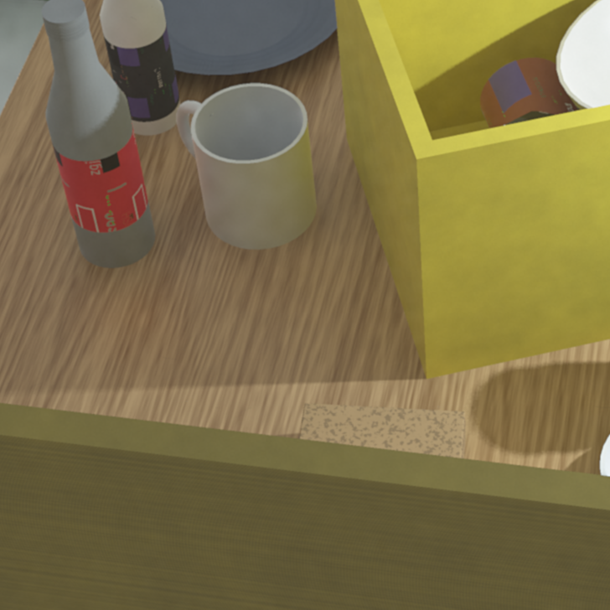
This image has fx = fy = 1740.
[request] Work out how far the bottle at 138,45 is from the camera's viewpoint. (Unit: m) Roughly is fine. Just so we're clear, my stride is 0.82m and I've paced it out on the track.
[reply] 1.4m.
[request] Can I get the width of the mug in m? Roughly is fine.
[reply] 0.1m.
